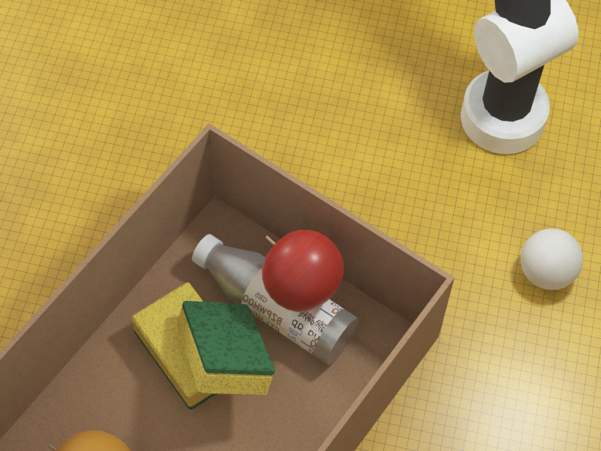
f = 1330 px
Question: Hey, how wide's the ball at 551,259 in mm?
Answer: 55 millimeters

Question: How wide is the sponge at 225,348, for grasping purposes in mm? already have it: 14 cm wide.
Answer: 140 millimeters

